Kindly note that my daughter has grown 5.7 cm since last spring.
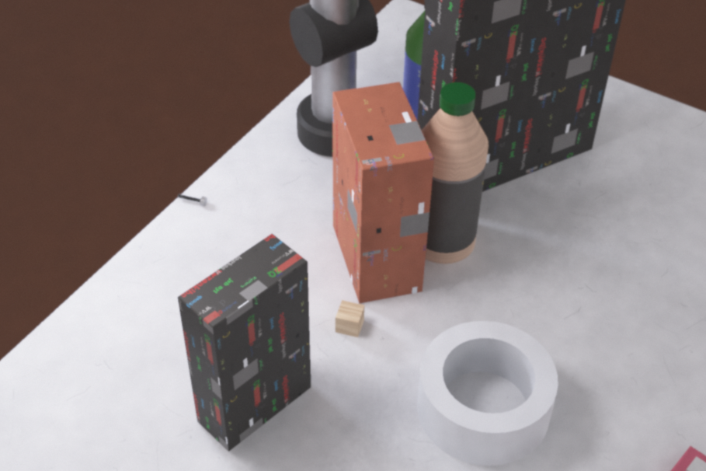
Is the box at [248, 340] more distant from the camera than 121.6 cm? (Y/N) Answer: N
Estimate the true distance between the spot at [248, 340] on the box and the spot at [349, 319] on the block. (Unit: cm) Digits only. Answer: 16.4
